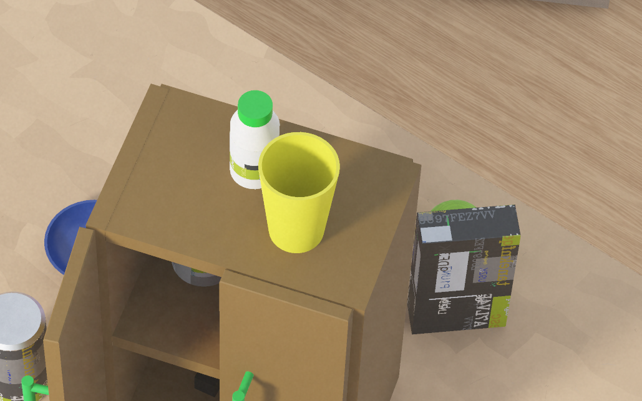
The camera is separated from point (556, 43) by 13.4 feet.
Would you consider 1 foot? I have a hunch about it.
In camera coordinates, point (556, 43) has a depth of 13.4 feet.
